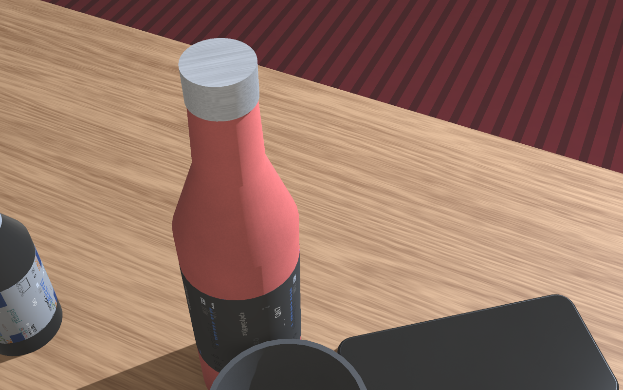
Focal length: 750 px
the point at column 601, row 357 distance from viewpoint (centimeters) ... 45.2
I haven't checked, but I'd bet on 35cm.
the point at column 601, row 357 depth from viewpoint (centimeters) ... 45.2
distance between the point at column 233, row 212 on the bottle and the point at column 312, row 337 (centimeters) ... 17.4
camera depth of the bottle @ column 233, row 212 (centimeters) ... 32
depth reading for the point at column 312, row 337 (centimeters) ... 47
